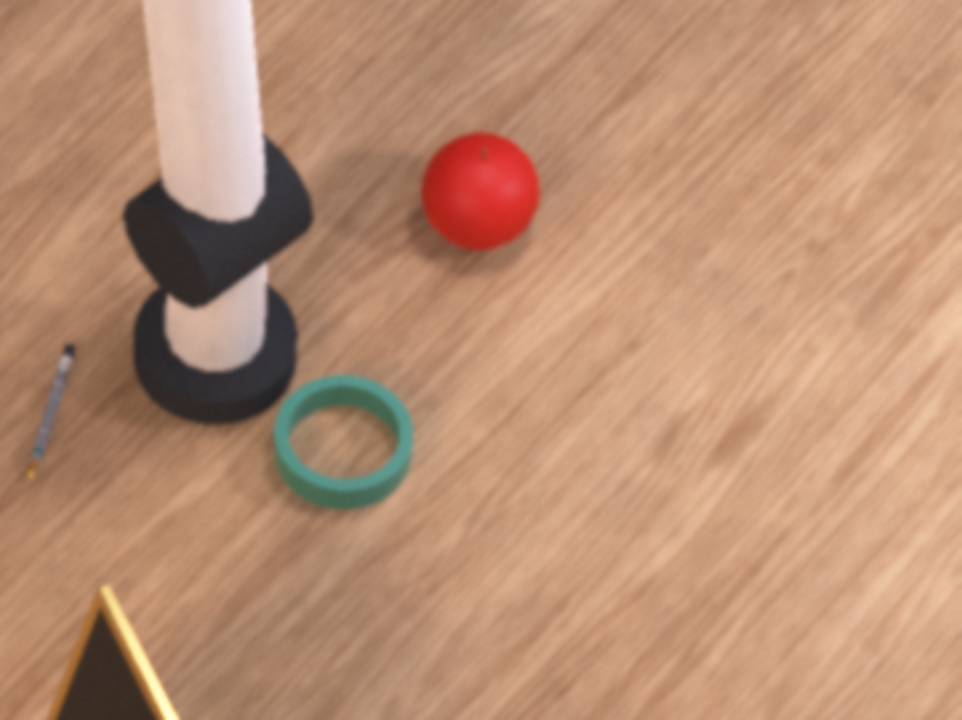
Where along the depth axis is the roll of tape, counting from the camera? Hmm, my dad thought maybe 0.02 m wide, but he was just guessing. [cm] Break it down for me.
Actual size ≈ 9.2 cm
Edges: (275, 442), (411, 442)
Size in the image = 411 - 275 = 136 px
Focal length ≈ 4680 px
Depth = focal length × actual size / size in the image = 4680 × 9.2 / 136 = 316.6 cm
